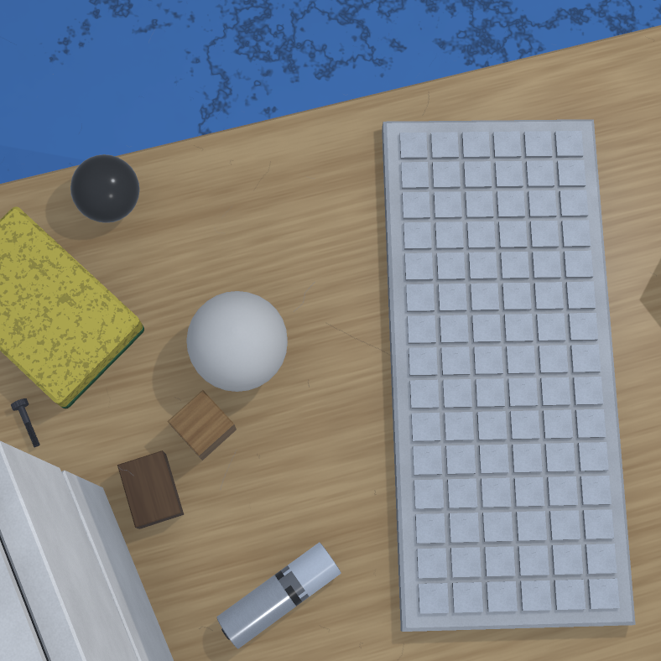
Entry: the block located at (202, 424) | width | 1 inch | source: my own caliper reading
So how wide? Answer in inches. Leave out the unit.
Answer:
1
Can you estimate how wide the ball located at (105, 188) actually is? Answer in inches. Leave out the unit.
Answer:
1.5
